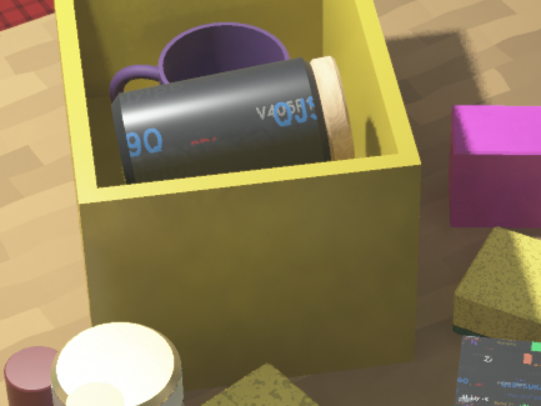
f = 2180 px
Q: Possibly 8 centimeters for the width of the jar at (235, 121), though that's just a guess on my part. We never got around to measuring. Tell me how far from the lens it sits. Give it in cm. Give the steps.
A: Actual span ≈ 6.3 cm
Edge pixels: (226, 72), (237, 171)
Apparent span = √((237 - 226)² + (171 - 72)²) = 100 px
Distance = focal length · actual span / apparent span = 2180 · 6.3 / 100 = 137.3 cm
